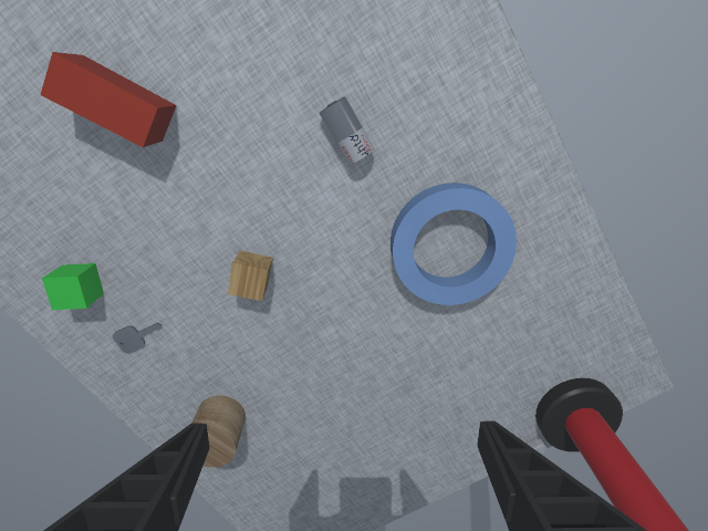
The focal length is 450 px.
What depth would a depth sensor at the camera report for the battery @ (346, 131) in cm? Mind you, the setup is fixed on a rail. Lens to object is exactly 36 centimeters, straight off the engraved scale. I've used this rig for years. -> 36
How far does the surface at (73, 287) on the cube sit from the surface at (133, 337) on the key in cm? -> 7.9
